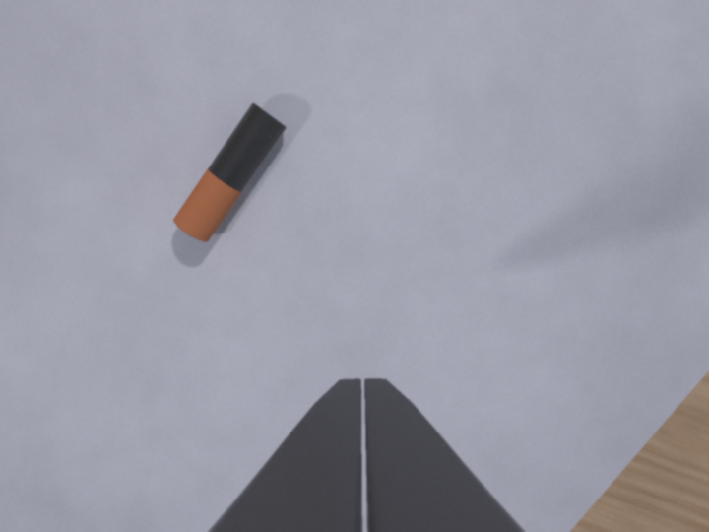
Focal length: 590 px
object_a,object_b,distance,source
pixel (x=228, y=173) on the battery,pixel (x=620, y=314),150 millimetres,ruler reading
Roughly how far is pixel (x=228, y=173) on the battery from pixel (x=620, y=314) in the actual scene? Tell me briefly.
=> From what you told me, 150 millimetres.
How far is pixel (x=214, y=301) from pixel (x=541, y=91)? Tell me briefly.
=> It comes to 139 millimetres.
